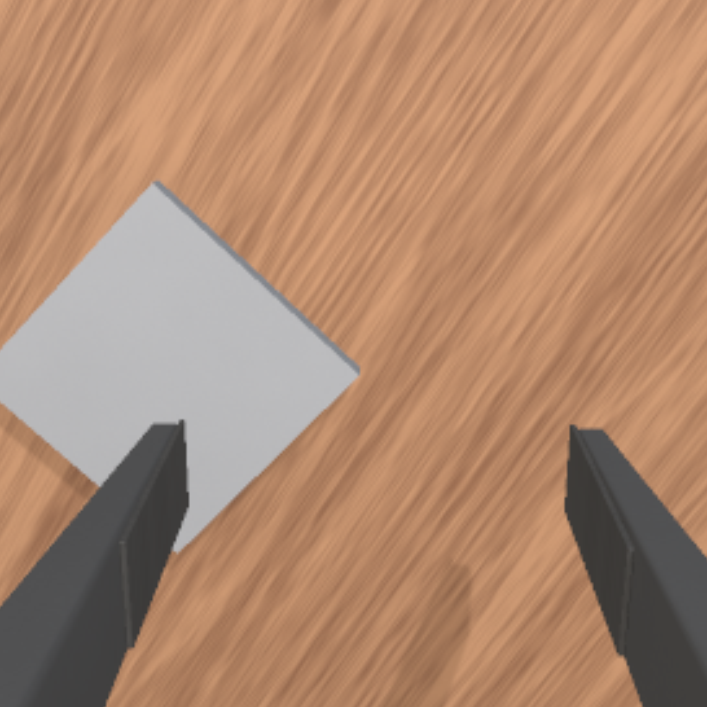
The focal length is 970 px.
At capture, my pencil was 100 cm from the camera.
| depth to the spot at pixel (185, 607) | 20.1 cm |
